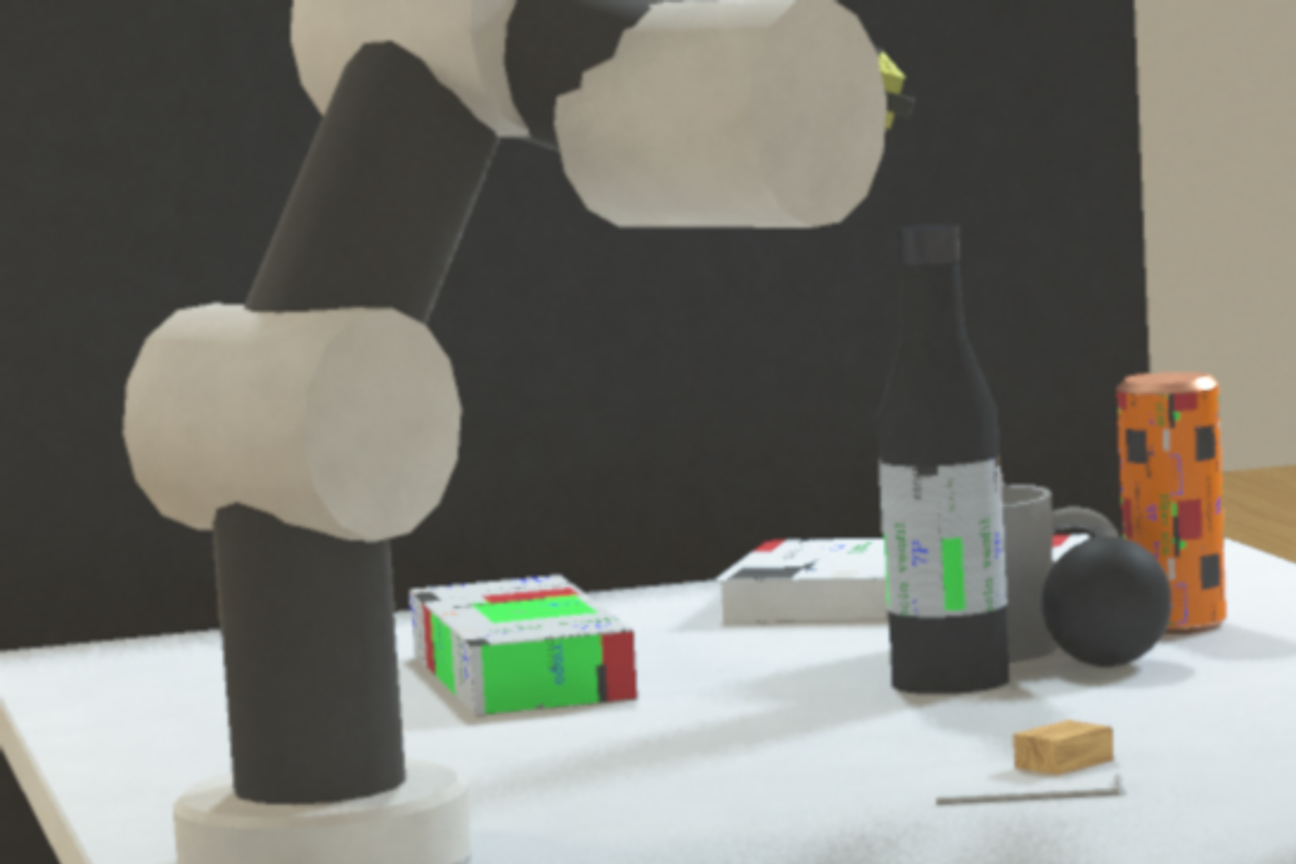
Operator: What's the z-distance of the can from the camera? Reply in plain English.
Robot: The depth is 223 centimetres.
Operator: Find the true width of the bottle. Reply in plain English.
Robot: About 6 centimetres across.
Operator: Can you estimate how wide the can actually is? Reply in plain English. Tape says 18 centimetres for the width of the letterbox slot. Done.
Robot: It measures about 5 centimetres.
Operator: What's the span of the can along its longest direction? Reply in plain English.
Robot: It comes to about 14 centimetres.
